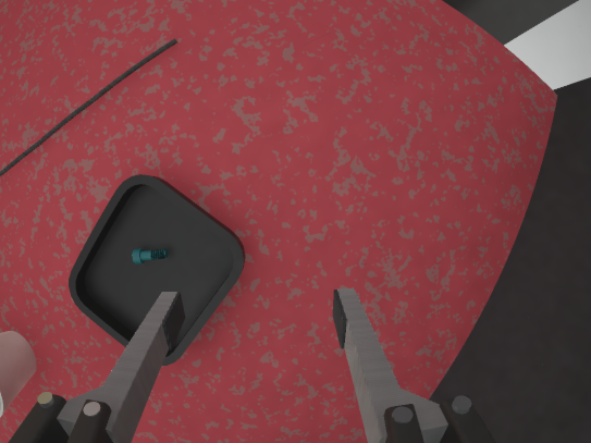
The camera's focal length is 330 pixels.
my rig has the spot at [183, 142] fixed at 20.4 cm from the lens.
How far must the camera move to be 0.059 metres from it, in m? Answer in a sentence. That comes to 0.145 metres.
